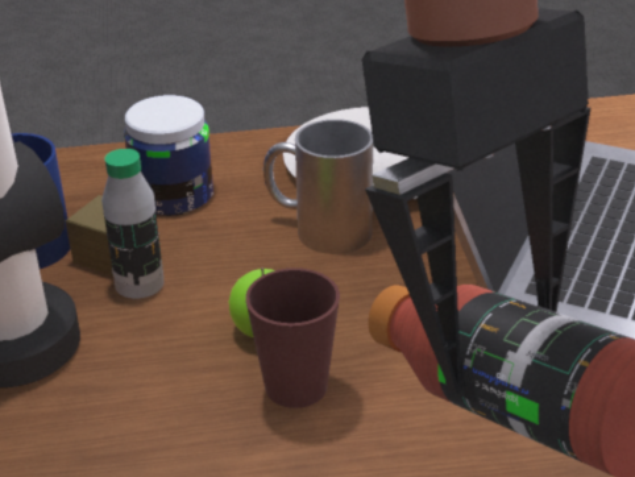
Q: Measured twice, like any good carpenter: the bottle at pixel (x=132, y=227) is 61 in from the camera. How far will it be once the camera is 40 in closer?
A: 21 in
